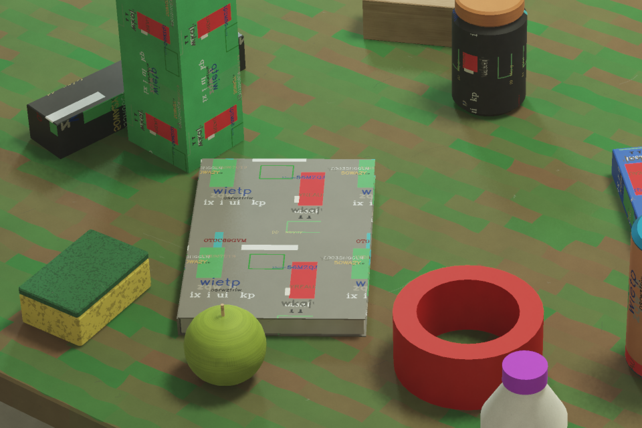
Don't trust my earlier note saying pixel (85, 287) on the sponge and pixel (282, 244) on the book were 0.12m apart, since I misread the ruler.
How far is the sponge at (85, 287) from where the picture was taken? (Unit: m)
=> 1.95m.
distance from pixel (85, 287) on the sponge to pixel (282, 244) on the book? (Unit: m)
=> 0.16m.
